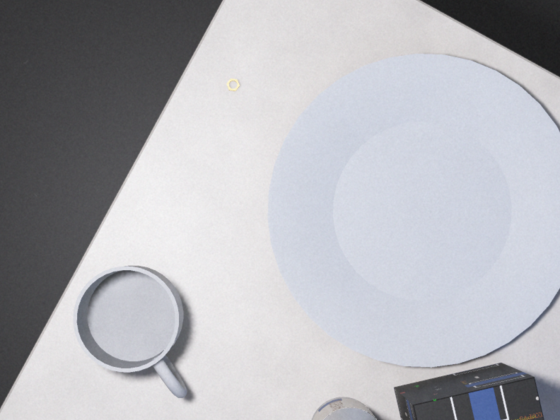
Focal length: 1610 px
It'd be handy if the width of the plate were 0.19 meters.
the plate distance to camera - 1.35 meters
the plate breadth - 0.26 meters
